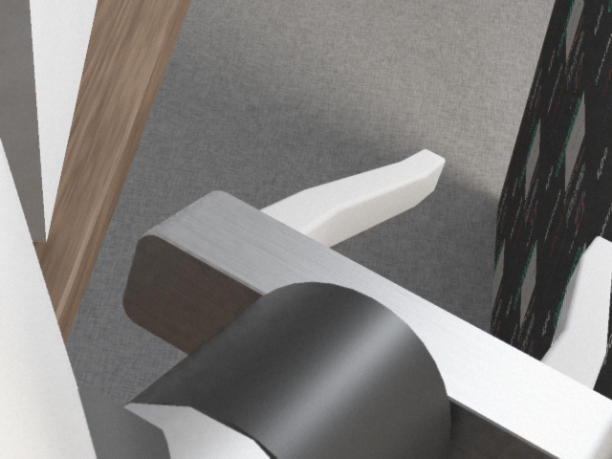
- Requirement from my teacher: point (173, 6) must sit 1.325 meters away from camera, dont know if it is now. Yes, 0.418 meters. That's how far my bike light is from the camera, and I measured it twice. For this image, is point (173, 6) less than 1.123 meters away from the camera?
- Yes
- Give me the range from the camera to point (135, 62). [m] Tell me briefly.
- In camera coordinates, point (135, 62) has a depth of 0.719 meters.
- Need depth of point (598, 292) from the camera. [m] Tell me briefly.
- The distance between the lens and point (598, 292) is 0.422 meters.
